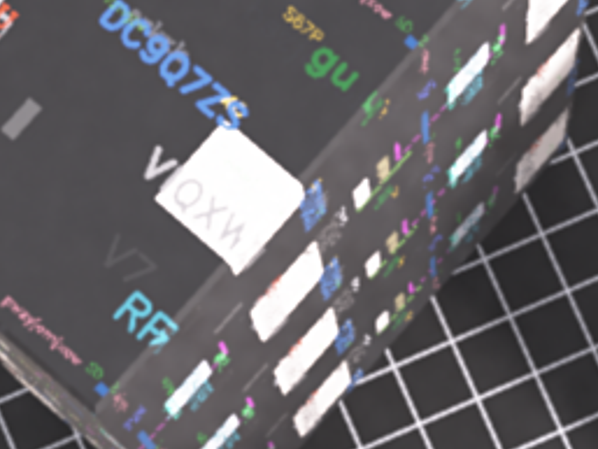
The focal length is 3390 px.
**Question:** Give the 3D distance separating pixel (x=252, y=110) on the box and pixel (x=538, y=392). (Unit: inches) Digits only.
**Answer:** 7

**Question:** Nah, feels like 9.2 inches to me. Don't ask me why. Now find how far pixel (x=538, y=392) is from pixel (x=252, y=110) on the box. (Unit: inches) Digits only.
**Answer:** 7

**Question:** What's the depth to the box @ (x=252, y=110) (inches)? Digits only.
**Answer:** 15.2

